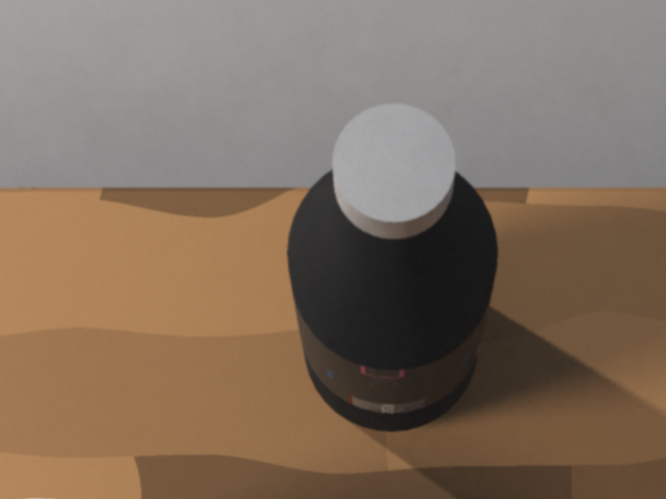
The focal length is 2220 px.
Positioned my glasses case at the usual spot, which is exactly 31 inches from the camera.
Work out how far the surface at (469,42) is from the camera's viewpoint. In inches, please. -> 59.1 inches.
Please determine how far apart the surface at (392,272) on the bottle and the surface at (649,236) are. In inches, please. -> 8.2 inches.
